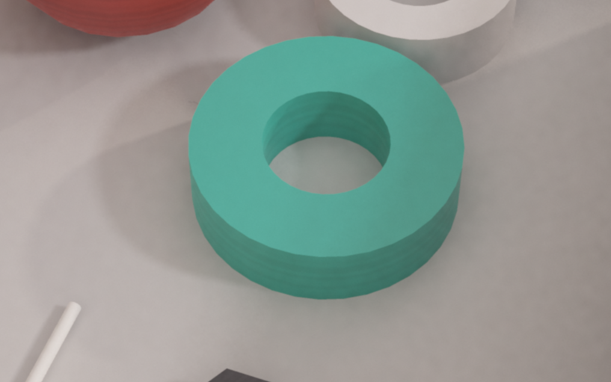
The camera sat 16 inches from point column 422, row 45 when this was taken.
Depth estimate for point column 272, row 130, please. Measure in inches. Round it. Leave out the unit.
16

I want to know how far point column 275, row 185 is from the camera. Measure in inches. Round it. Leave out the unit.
15

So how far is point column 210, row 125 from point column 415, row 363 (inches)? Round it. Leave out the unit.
3

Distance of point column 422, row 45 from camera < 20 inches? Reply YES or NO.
YES

